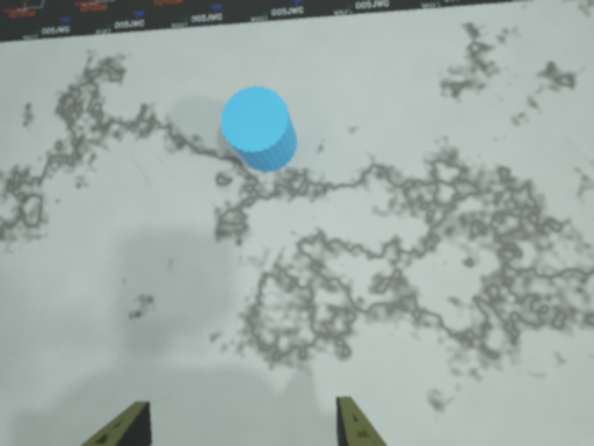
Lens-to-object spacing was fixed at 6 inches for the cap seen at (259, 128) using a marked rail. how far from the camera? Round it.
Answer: 6 inches
